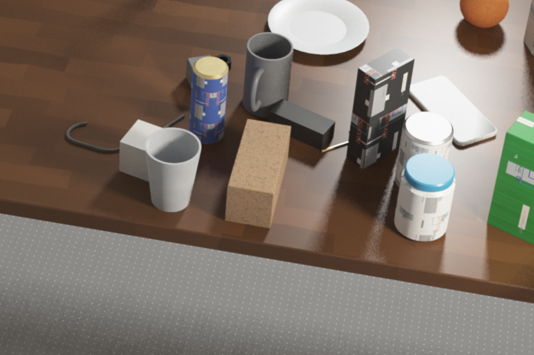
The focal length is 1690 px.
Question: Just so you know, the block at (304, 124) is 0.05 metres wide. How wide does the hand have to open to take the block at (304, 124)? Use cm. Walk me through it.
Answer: Real size ≈ 5.0 cm, as given
There's nothing to calculate: the width is 5.0 cm.
